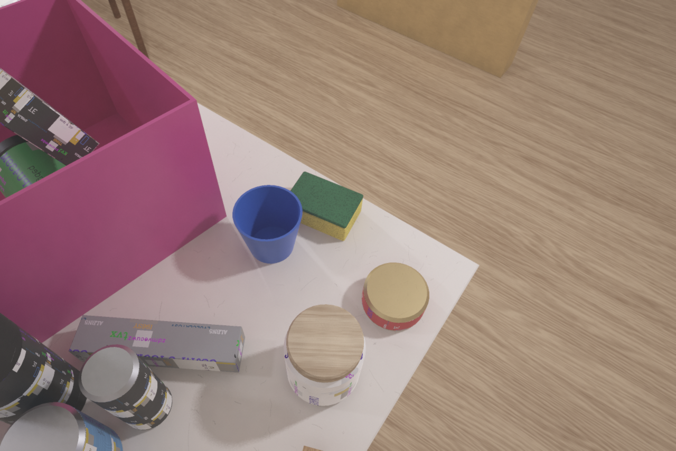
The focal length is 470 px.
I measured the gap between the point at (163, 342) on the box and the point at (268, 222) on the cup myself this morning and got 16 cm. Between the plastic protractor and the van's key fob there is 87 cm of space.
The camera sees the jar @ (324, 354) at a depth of 35.3 cm.
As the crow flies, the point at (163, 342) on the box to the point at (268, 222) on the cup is 16 cm.
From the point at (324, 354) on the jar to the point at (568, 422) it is 75.2 cm.
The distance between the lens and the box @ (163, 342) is 40.1 cm.
